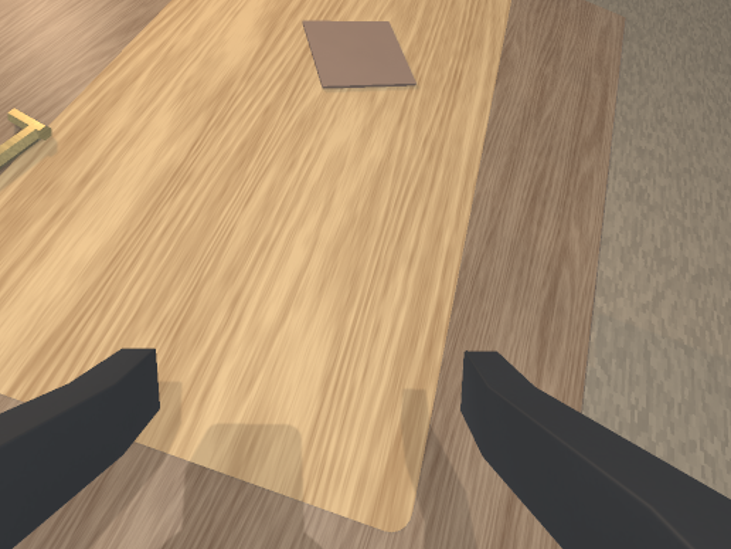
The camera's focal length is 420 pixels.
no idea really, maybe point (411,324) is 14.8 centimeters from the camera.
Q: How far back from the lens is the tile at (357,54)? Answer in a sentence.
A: It's roughly 28.9 centimeters from the lens.
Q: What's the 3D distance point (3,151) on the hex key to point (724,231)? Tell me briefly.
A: Around 165.3 centimeters, point to point.
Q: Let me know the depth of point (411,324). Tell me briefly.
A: Roughly 21.2 centimeters from the viewpoint.
